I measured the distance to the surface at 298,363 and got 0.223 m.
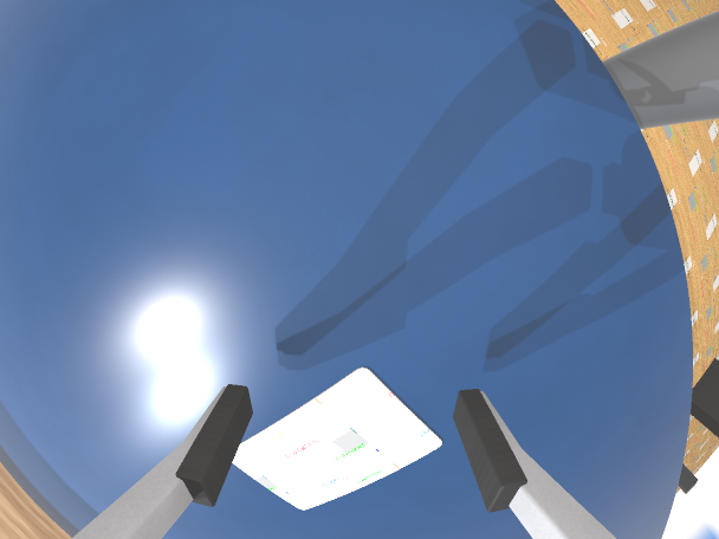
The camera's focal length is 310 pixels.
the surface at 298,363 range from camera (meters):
0.223
